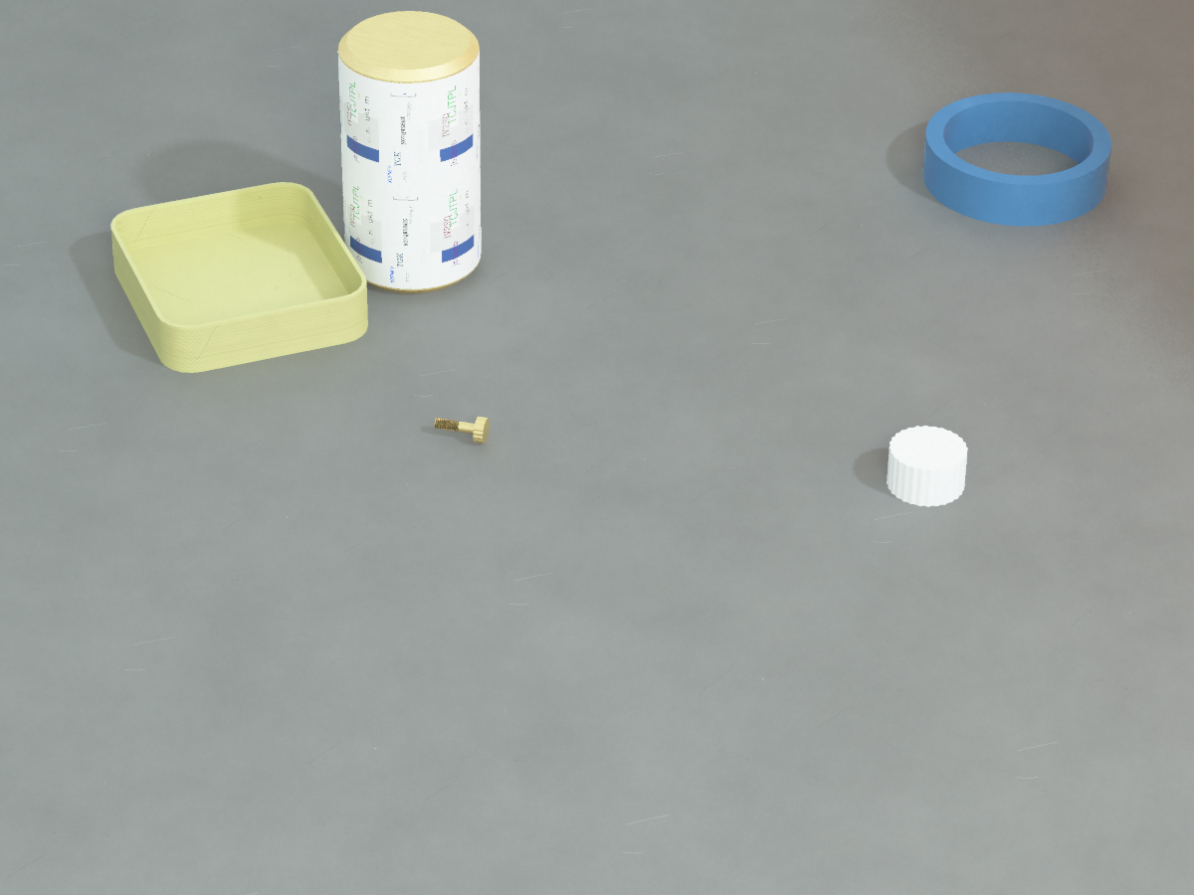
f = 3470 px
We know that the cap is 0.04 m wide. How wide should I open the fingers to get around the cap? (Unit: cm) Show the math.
Actual span = 4.0 cm (your figure)
Answer: 4.0 cm
